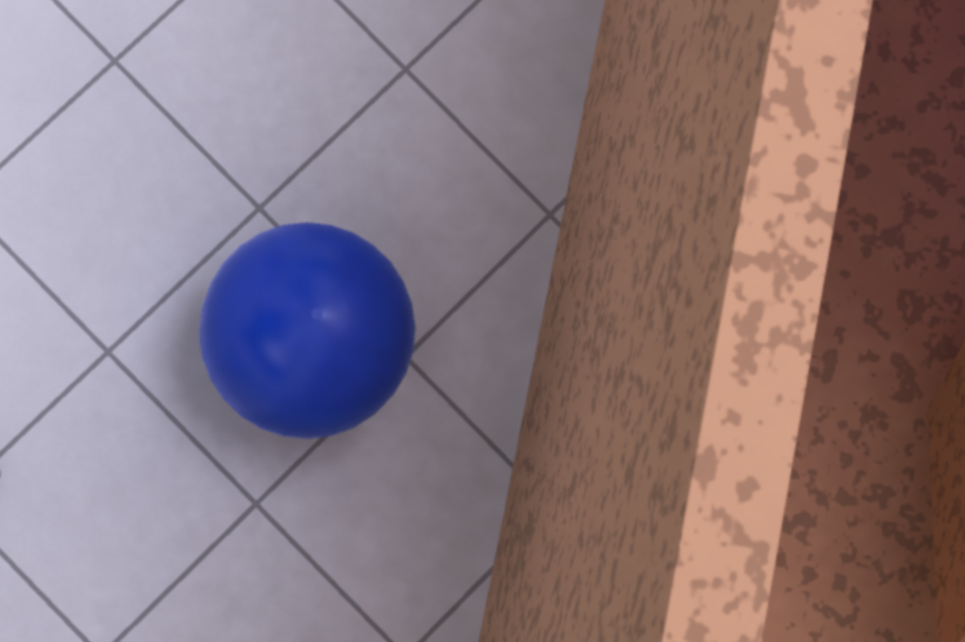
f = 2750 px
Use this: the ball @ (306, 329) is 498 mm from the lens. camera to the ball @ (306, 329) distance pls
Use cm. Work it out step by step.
Depth ≈ 49.8 cm (from the question)
Answer: 49.8 cm
